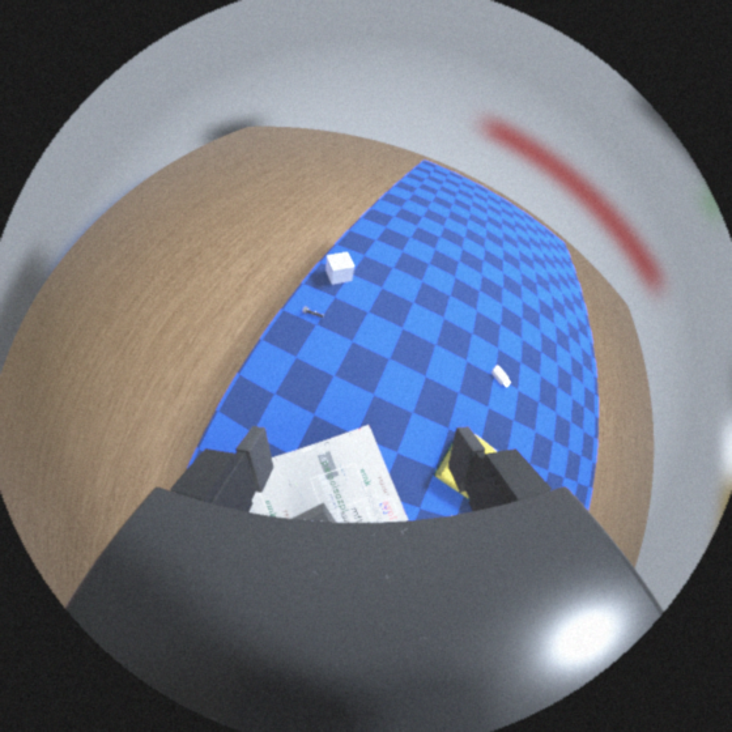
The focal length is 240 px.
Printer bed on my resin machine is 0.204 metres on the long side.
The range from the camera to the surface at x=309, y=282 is 0.365 metres.
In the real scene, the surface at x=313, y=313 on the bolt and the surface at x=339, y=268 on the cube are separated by 0.08 metres, point to point.
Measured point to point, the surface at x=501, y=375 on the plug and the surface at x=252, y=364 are 0.379 metres apart.
